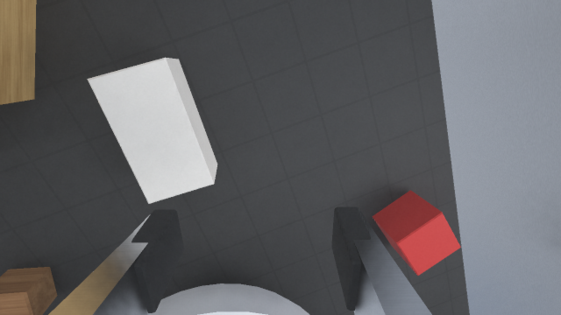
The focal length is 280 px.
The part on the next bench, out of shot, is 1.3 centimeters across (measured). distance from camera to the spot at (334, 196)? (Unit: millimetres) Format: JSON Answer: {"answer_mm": 203}
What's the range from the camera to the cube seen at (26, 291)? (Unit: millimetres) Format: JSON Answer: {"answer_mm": 164}
